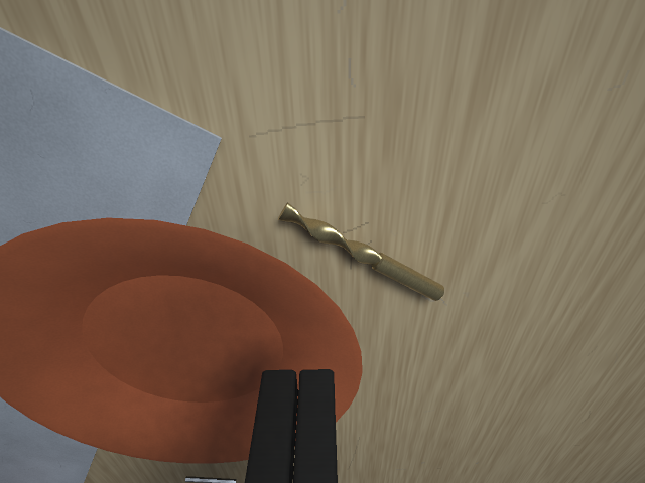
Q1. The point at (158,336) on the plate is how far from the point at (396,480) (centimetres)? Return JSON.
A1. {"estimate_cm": 20.5}

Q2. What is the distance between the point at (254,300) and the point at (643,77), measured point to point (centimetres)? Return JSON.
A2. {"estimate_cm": 14}

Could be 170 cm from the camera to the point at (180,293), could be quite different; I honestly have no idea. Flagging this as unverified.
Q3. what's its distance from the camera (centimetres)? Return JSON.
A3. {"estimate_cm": 13.2}

